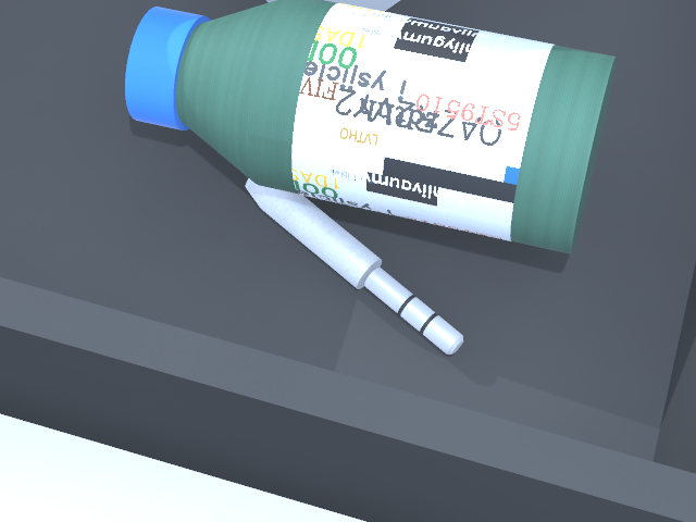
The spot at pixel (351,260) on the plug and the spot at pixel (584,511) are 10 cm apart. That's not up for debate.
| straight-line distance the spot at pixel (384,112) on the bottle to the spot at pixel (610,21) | 10 cm |
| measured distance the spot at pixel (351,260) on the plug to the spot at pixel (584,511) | 10 cm |
